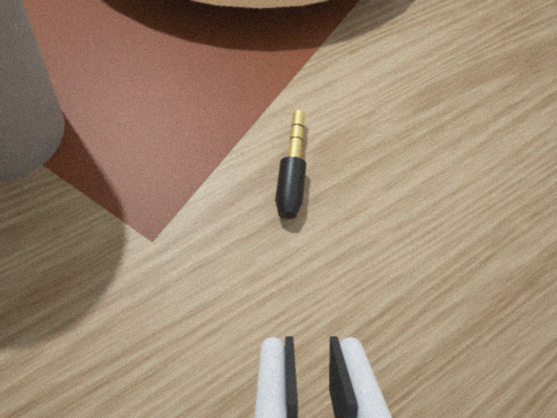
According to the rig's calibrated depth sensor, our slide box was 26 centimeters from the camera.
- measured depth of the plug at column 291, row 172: 20 centimeters
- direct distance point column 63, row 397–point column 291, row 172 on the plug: 13 centimeters
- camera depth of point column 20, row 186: 20 centimeters
